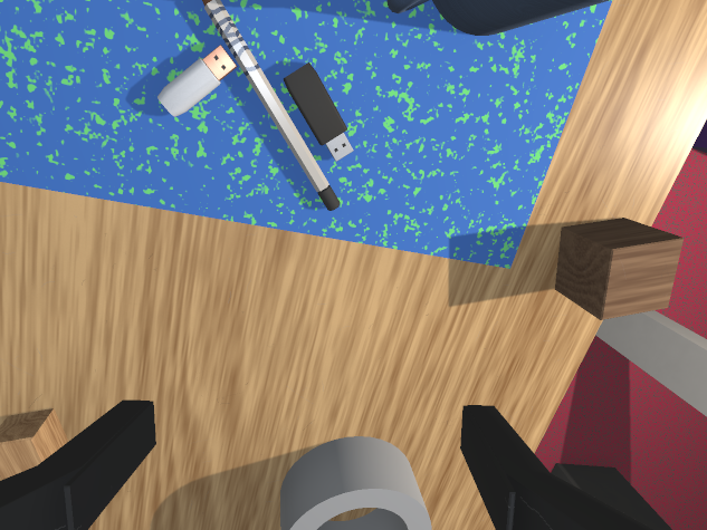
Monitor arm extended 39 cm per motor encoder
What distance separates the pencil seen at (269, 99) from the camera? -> It's 21.9 cm away.
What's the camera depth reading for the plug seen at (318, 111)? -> Its depth is about 22.5 cm.
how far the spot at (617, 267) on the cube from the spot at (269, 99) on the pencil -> That's roughly 22.3 cm.
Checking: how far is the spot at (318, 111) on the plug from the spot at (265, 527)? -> 33 cm or so.
